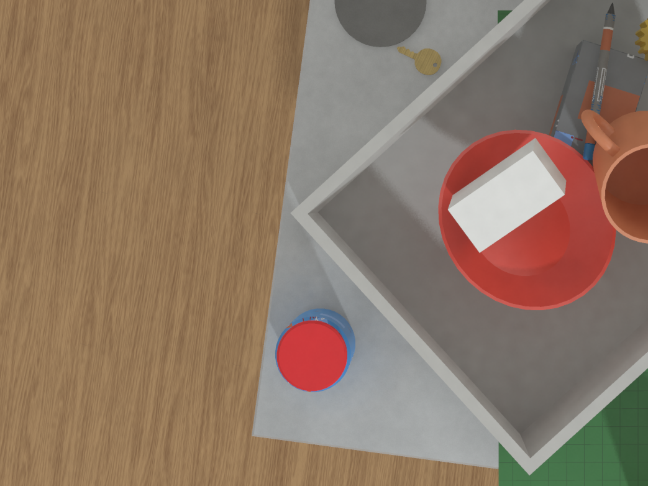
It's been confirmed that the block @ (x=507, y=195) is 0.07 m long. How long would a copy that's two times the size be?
Going by the figure you gave, it's 0.14 m.
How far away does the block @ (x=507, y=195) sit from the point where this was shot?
That's 1.22 m.
